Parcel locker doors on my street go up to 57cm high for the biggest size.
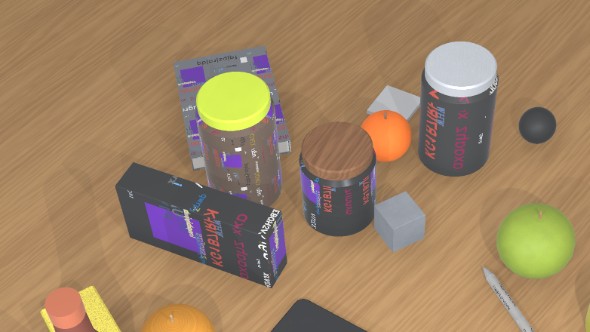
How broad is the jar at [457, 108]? ~8cm
